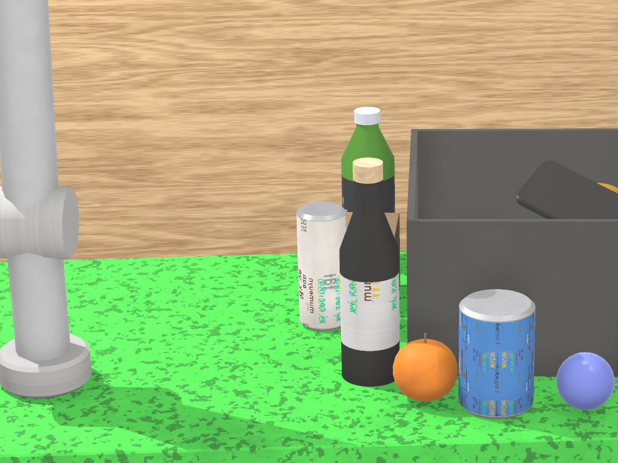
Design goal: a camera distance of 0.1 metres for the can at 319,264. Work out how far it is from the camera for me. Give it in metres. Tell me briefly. In camera coordinates, the can at 319,264 has a depth of 1.96 metres.
